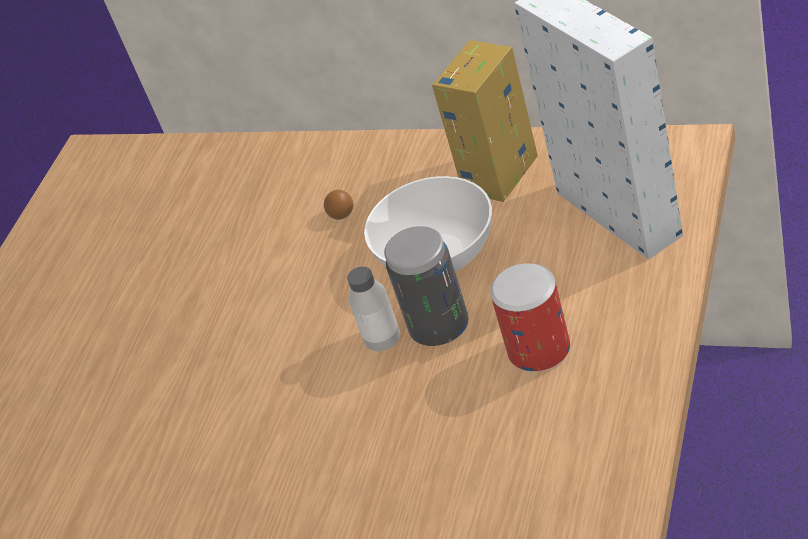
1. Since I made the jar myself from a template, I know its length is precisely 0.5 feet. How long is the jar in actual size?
0.5 feet
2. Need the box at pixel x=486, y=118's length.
Around 0.7 feet
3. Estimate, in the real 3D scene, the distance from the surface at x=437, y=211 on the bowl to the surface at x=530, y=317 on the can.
Around 1.1 feet
